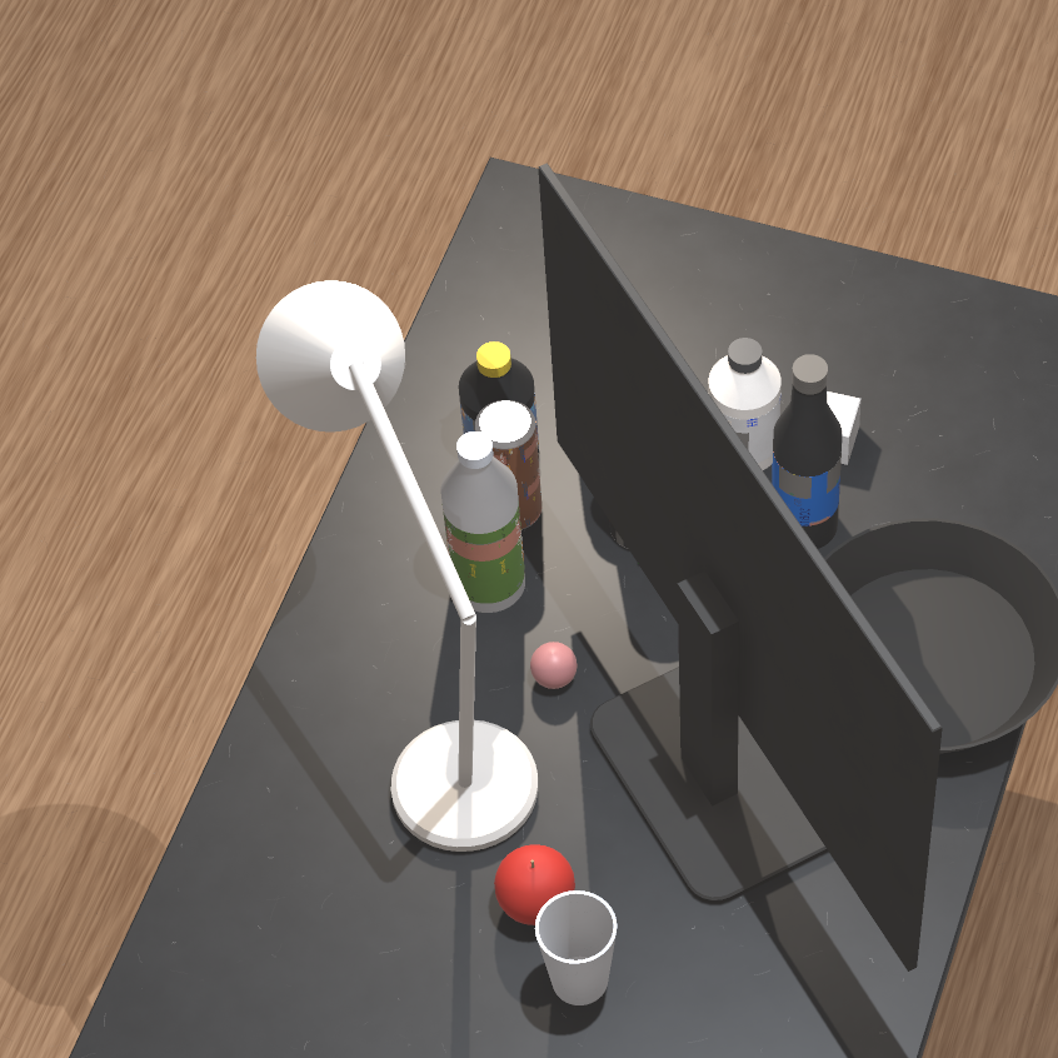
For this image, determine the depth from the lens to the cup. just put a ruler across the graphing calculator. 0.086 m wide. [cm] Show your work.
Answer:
Real size: about 5.9 cm
Edges: (540, 947), (613, 947)
Size in the image = 613 - 540 = 73 px
Focal length: about 3330 px
Distance = focal length * real size / size in the image = 3330 * 5.9 / 73 = 269.1 cm
